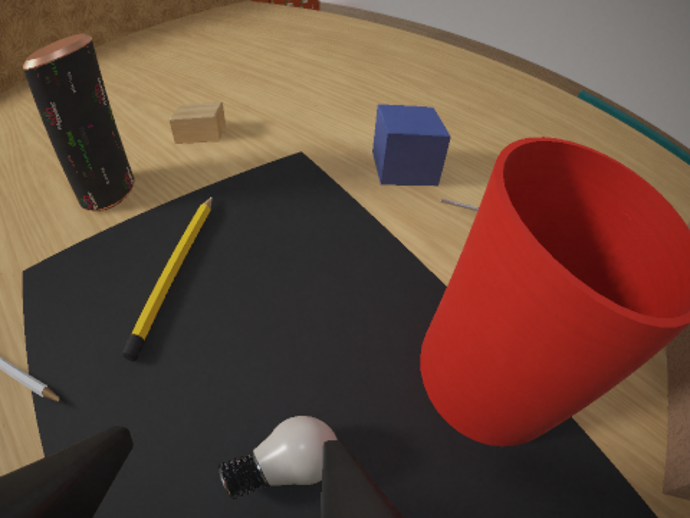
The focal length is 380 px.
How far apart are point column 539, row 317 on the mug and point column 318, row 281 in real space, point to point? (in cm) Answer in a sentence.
The straight-line distance between point column 539, row 317 on the mug and point column 318, row 281 is 14.5 cm.
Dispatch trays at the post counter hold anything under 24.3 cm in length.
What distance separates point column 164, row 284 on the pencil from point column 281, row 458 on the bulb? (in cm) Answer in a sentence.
Point column 164, row 284 on the pencil and point column 281, row 458 on the bulb are 12.7 cm apart.
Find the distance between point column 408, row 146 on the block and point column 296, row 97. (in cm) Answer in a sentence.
Measured in 3D, the distance from point column 408, row 146 on the block to point column 296, row 97 is 19 cm.
